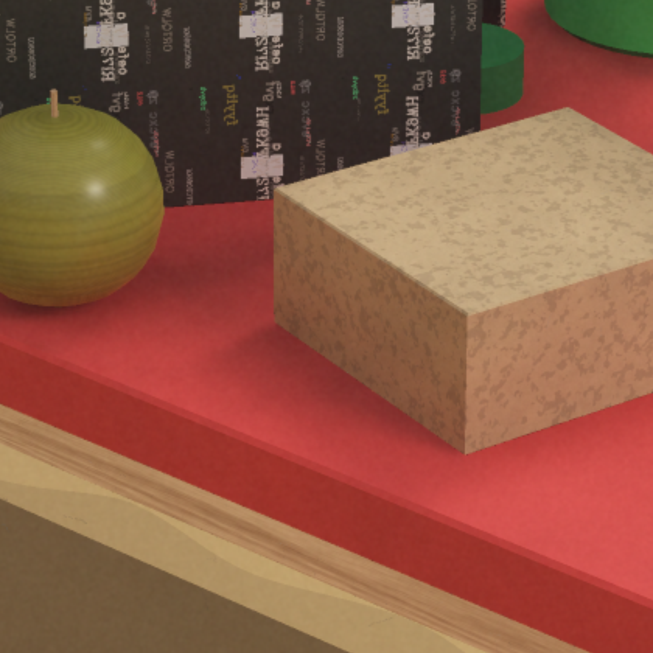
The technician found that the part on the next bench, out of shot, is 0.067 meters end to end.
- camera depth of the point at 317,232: 1.38 meters
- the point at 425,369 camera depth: 1.34 meters
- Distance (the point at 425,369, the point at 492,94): 0.28 meters
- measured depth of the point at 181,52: 1.49 meters
